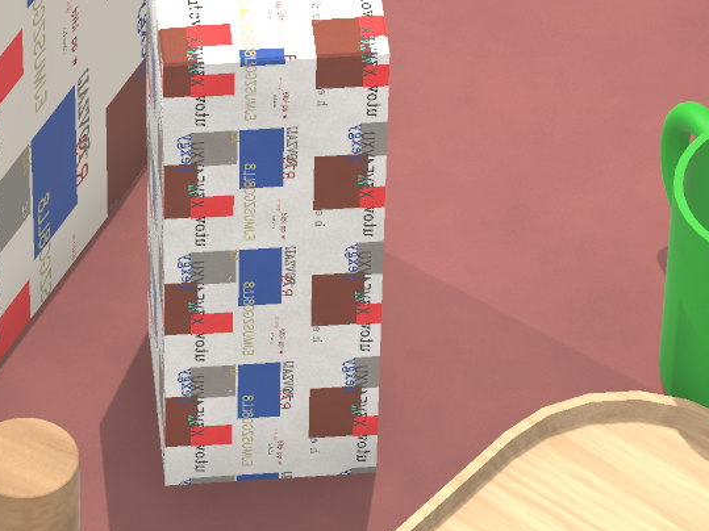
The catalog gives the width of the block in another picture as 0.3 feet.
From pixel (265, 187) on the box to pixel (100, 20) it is 0.4 feet.
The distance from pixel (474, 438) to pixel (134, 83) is 0.6 feet.
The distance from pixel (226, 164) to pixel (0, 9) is 0.3 feet.
